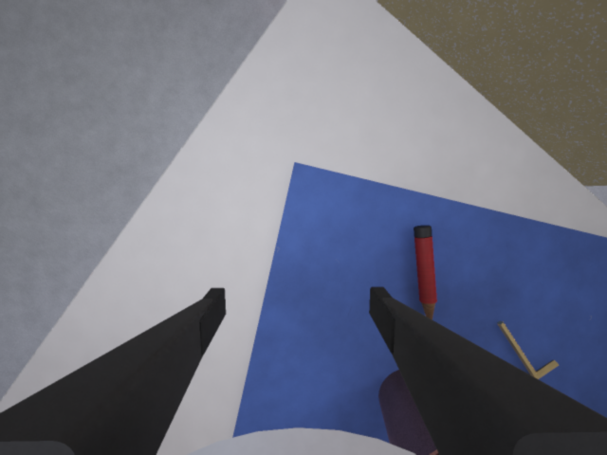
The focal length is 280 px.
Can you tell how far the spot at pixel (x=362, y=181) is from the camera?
about 285 mm
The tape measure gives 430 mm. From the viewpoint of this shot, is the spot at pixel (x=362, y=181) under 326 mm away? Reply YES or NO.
NO
